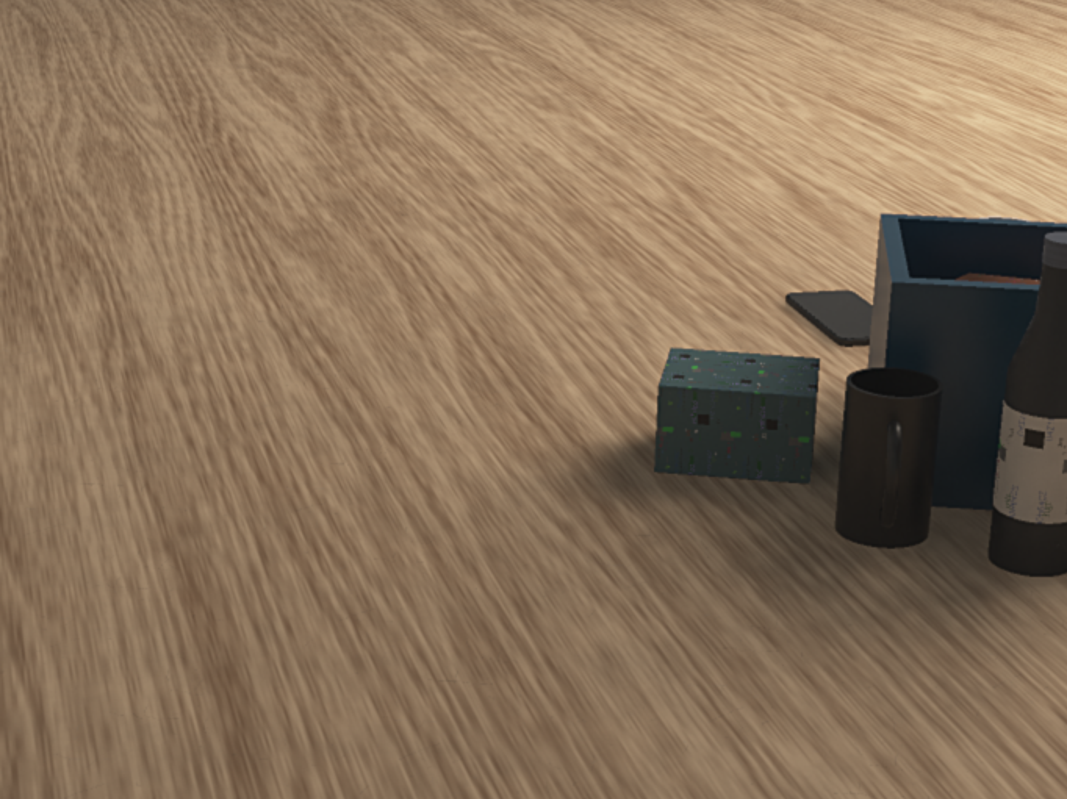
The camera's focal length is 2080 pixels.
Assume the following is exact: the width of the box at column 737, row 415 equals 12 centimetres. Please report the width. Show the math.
Physical size ≈ 12.0 cm (from the question)
Answer: 12.0 cm
